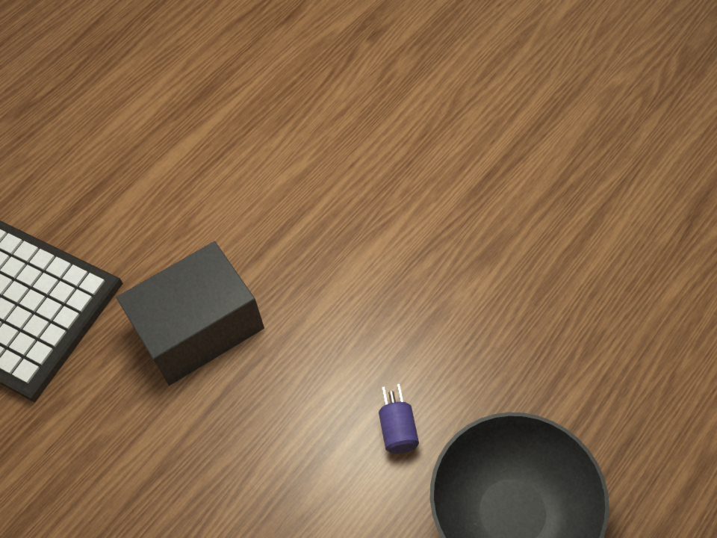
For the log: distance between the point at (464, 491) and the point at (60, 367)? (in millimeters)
Approximately 363mm.
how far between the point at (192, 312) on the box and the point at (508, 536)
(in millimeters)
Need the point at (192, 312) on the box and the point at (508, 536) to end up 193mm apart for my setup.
Approximately 309mm.
